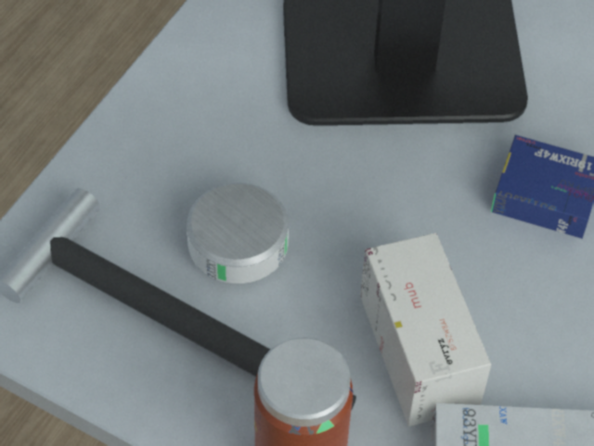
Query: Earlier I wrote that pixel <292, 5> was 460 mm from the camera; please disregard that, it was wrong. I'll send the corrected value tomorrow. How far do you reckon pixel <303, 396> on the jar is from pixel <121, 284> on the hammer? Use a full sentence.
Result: The vector from pixel <303, 396> on the jar to pixel <121, 284> on the hammer has a length of 246 mm.
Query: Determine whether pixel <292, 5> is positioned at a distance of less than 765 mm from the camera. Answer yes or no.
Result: No.
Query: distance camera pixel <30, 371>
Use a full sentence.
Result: Pixel <30, 371> sits 1150 mm from the camera.
